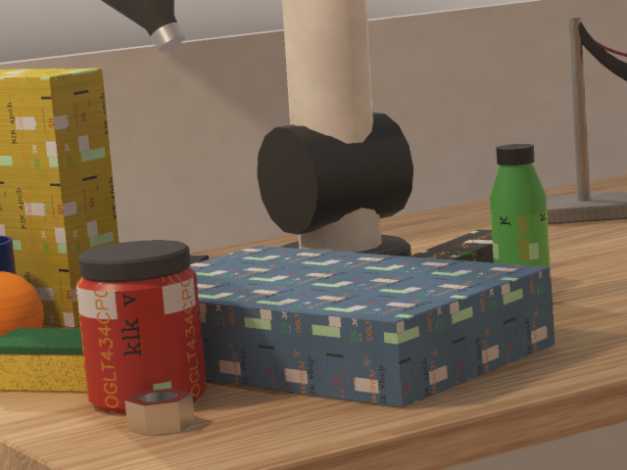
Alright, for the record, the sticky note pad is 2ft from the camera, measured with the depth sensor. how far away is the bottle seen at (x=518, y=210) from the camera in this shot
Roughly 4.9ft
